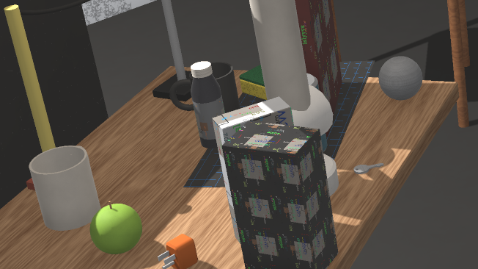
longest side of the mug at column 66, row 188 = 12cm
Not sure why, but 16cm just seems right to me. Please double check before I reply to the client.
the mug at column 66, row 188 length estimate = 12cm
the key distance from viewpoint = 152cm
